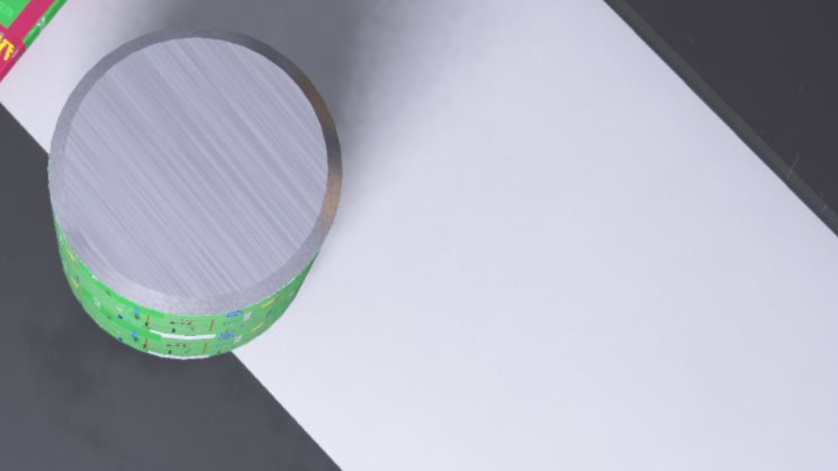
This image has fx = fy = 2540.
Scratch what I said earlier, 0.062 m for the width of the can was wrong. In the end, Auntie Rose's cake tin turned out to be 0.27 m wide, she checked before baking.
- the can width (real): 0.073 m
